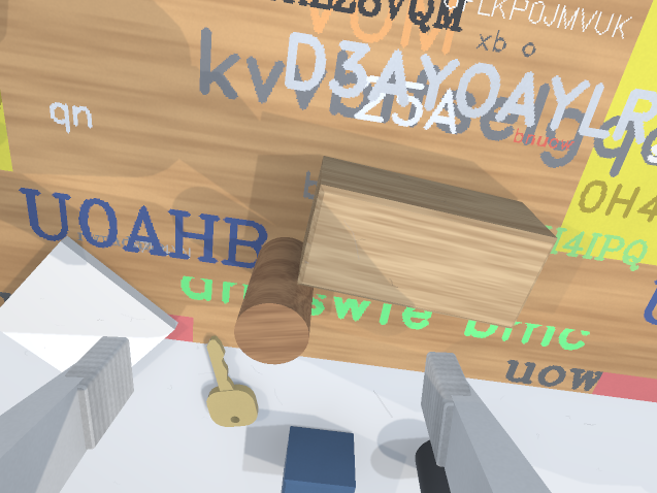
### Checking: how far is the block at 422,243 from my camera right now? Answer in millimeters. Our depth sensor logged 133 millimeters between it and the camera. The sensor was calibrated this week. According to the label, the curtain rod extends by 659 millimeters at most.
133

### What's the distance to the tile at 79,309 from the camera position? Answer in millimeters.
178

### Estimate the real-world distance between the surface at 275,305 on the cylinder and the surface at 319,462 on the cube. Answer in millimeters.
99

